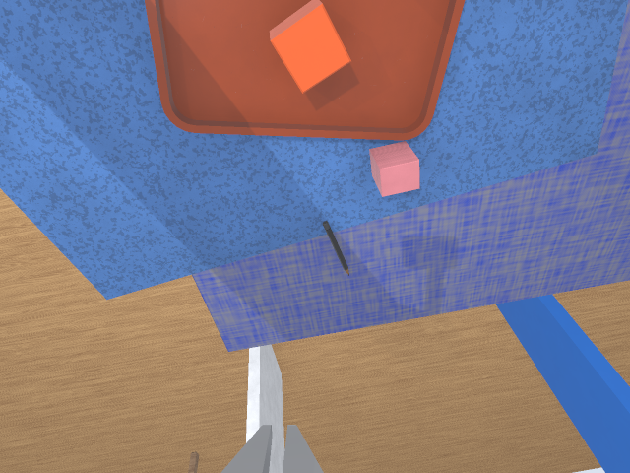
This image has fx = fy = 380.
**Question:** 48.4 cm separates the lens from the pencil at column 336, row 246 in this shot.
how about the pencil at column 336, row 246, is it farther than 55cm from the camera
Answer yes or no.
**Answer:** No.

